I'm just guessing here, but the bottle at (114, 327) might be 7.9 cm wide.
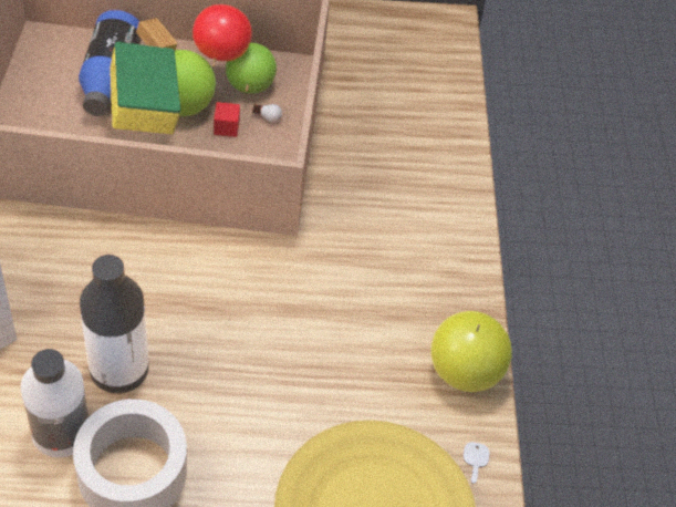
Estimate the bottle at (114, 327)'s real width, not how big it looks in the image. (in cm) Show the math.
Depth ≈ 118.0 cm
Endpoints: (83, 326), (145, 321)
Size in pixels = √((145 − 83)² + (326 − 321)²) = 62 px
Focal length ≈ 1220 px
True size = depth × size in pixels ÷ focal length = 118.0 × 62 ÷ 1220 = 6.0 cm
